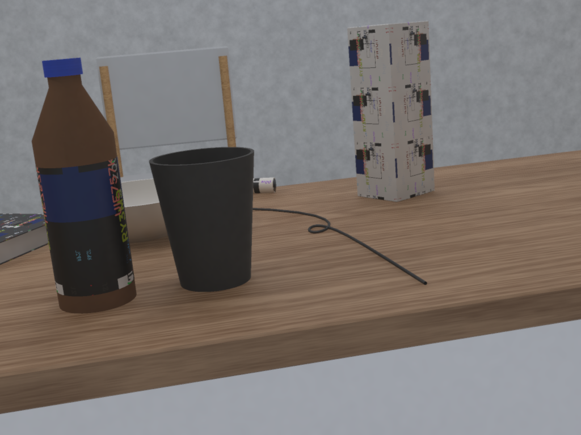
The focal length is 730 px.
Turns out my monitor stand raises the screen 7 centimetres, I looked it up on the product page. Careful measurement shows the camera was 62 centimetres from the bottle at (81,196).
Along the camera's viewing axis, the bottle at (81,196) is 62 centimetres out.
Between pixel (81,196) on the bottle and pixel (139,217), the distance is 20 centimetres.
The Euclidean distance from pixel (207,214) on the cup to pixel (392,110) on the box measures 37 centimetres.
